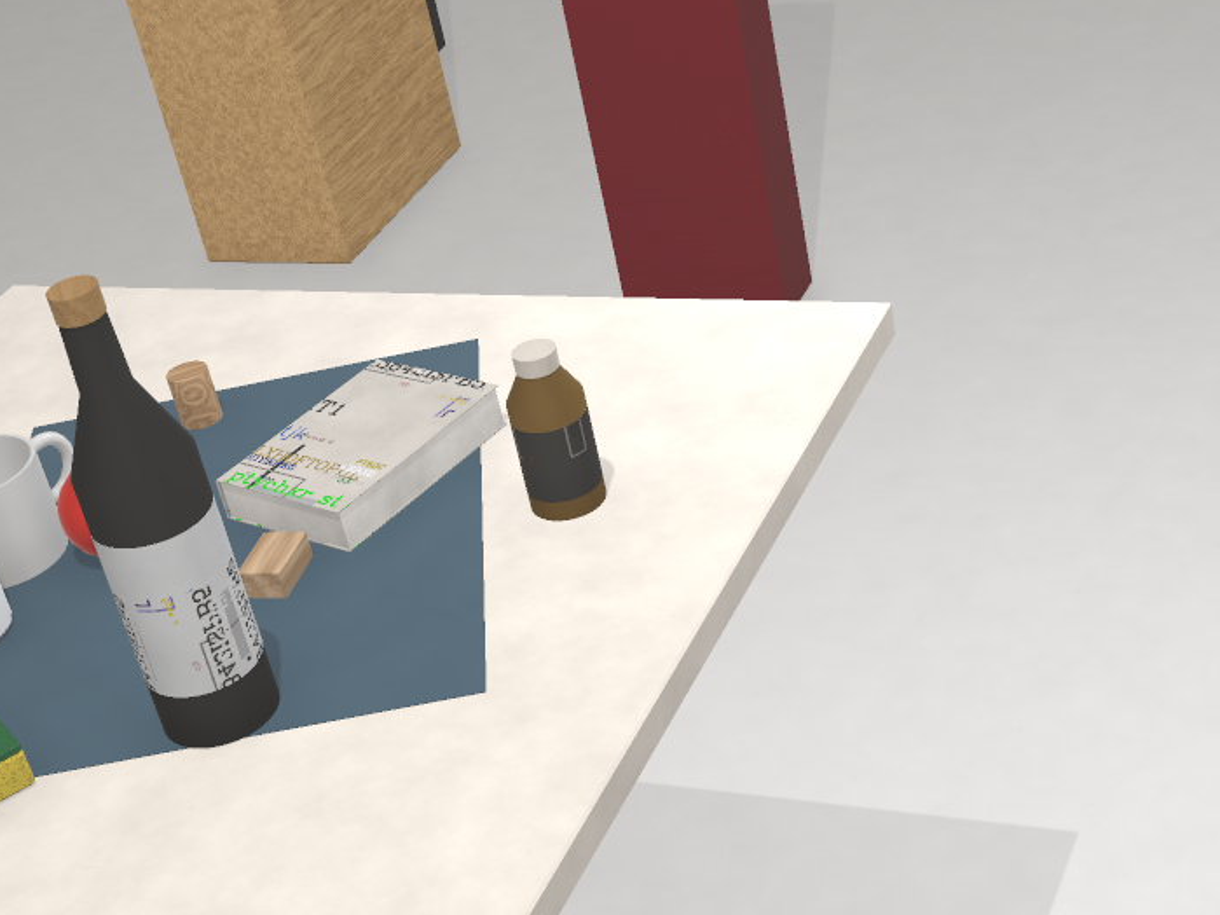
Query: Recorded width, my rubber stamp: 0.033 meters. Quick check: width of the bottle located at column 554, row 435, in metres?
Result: 0.05 meters
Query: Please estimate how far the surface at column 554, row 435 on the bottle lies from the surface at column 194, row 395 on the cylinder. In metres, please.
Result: 0.36 meters
